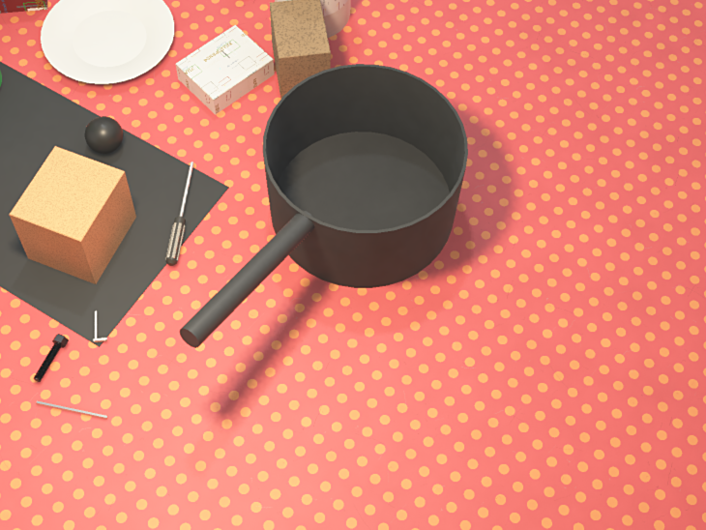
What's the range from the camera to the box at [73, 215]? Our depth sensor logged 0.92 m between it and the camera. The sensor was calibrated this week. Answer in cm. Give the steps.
Depth: about 92.0 cm, as given
Answer: 92.0 cm
